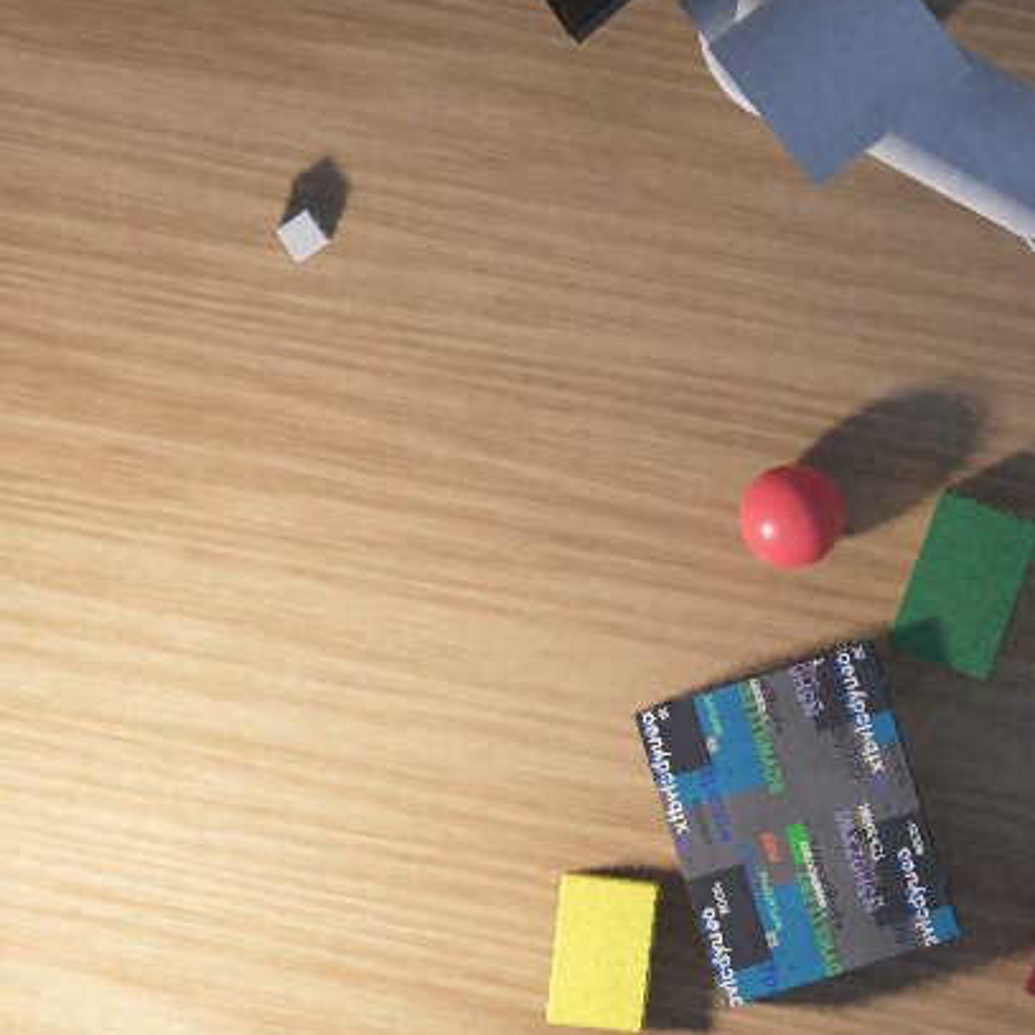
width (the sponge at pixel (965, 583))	7 centimetres
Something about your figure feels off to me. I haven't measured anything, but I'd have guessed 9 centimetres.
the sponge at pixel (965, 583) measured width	7 centimetres
